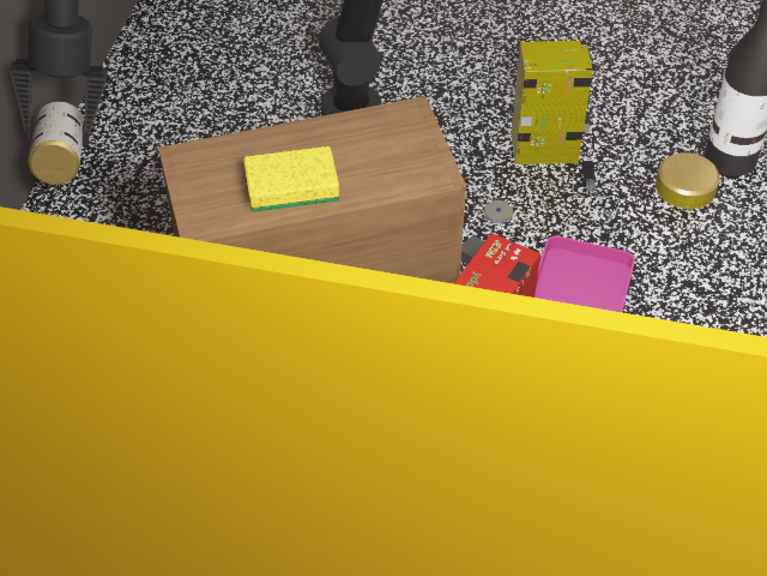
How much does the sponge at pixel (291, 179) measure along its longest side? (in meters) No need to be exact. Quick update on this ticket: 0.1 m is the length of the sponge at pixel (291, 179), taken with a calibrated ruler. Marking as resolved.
0.1
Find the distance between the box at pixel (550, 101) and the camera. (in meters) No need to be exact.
1.8
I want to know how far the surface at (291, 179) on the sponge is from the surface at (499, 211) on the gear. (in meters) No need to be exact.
0.5
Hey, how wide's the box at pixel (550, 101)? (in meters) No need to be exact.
0.1
